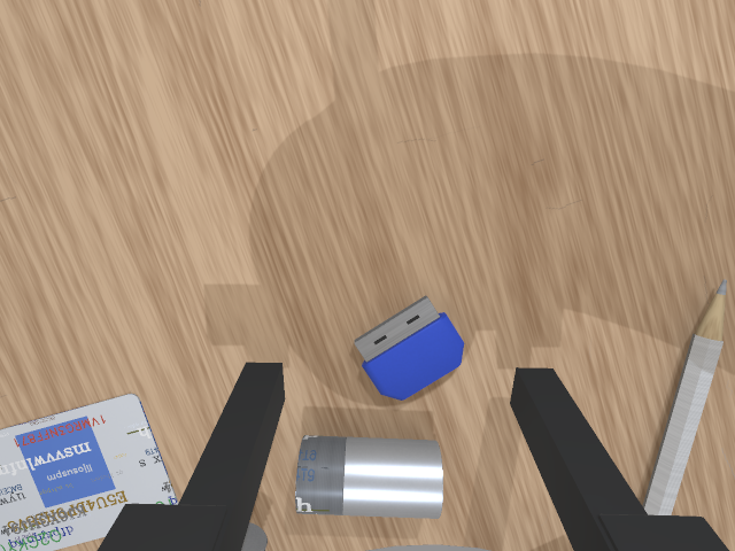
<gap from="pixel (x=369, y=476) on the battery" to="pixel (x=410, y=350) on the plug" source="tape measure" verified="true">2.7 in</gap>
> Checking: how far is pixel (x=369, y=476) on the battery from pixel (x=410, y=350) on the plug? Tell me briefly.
Straight-line distance, pixel (x=369, y=476) on the battery to pixel (x=410, y=350) on the plug: 2.7 in.
